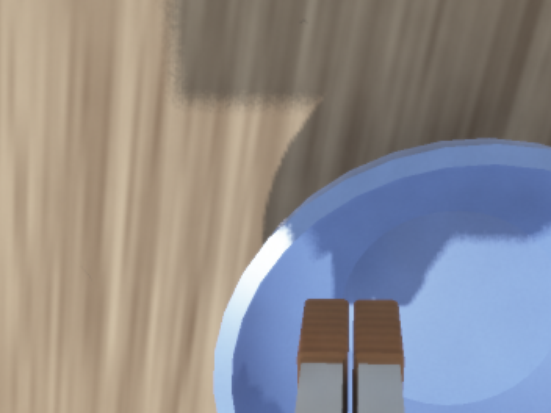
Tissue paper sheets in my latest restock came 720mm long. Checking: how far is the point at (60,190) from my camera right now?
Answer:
~136mm.
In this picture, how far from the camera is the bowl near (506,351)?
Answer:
~132mm.
